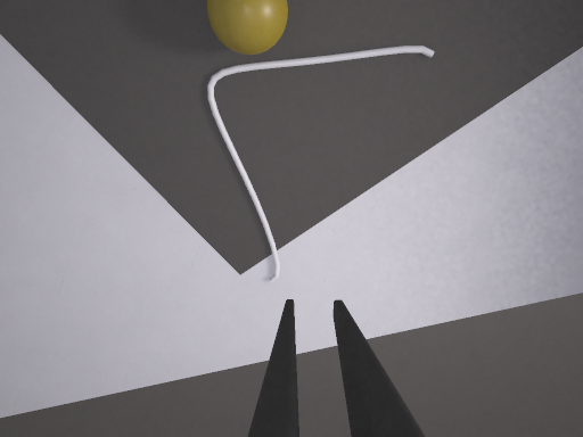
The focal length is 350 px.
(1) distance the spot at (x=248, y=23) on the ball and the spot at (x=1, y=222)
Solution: Around 12.2 in.
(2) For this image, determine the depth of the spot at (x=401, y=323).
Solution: Around 16.5 in.
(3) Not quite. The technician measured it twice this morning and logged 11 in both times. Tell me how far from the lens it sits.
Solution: 11 in.
